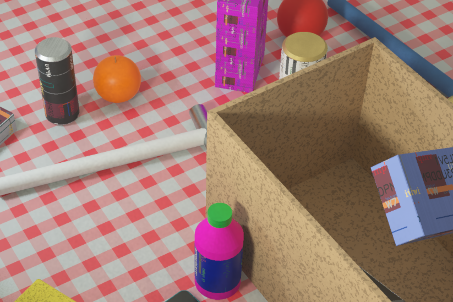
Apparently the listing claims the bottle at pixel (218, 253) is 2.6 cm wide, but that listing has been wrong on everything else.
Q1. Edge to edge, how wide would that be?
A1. 6 cm

